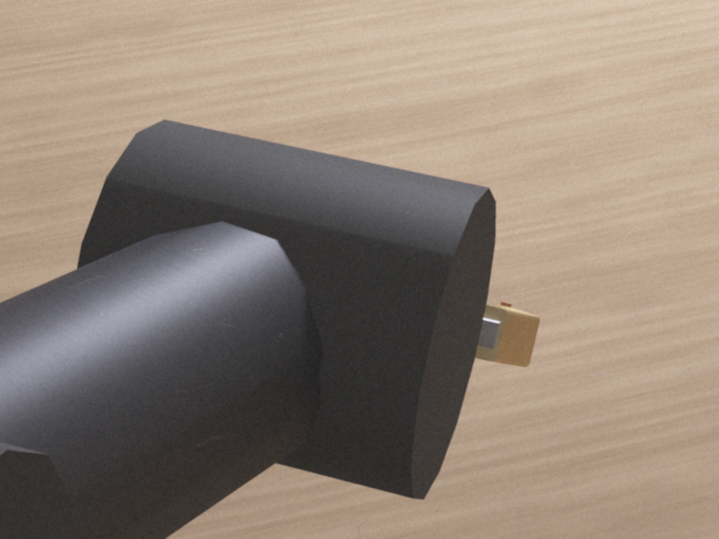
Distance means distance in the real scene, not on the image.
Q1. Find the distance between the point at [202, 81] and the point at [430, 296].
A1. 78.7 cm

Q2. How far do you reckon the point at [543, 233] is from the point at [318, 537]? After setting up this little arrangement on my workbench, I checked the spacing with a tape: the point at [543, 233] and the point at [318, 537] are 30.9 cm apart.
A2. 30.9 cm

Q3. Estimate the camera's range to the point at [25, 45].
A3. 125.9 cm

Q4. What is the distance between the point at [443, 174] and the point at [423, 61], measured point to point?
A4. 14.3 cm

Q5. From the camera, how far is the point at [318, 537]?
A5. 90 cm

